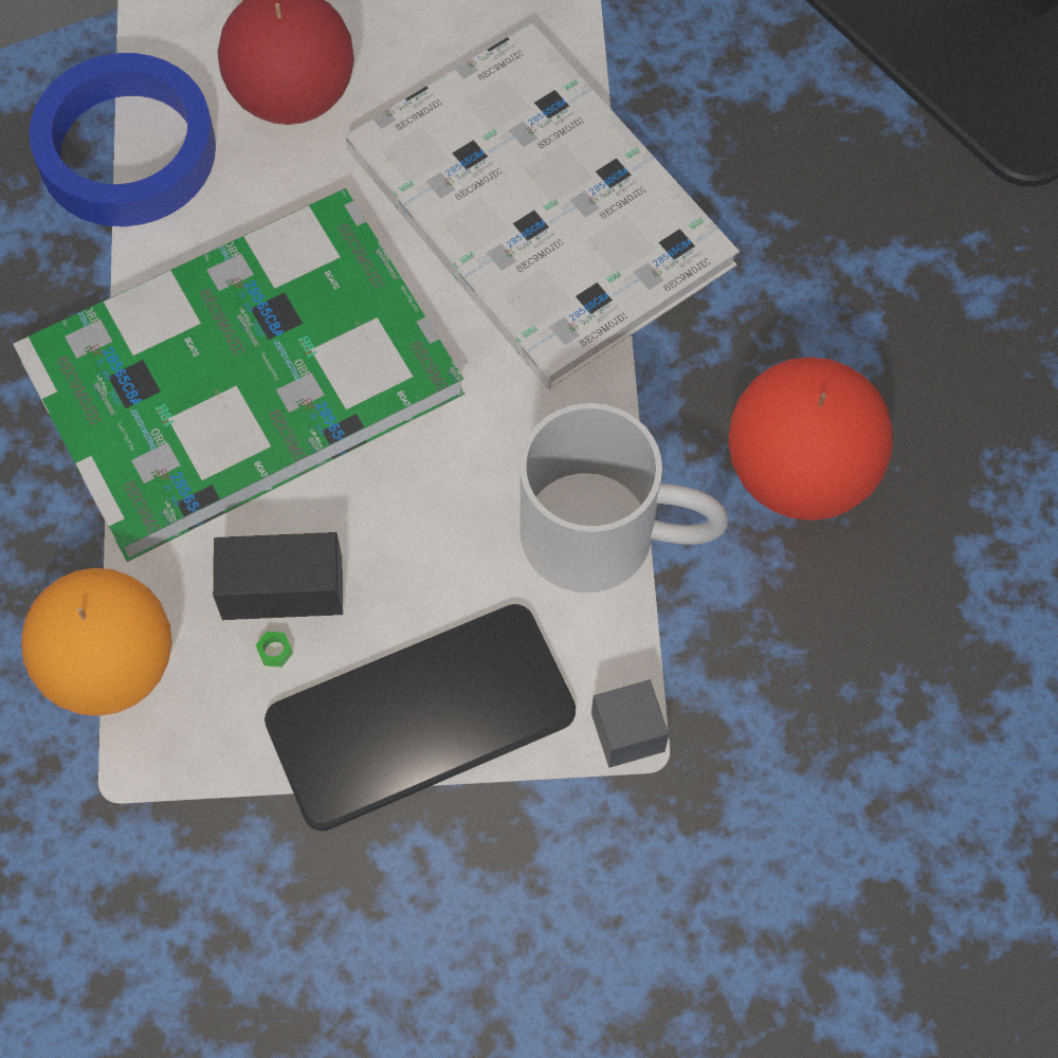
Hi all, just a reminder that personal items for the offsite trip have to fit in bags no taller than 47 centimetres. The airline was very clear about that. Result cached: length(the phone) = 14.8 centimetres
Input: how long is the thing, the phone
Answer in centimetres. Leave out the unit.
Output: 14.8
